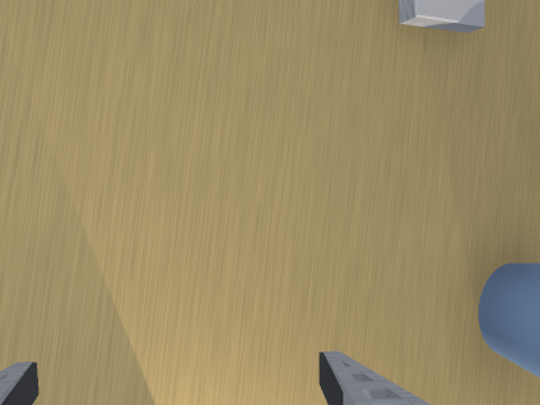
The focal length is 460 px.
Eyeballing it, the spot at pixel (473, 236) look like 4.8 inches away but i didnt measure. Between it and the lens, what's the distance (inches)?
12.8 inches, roughly.
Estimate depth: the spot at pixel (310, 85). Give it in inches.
That's 10.1 inches.
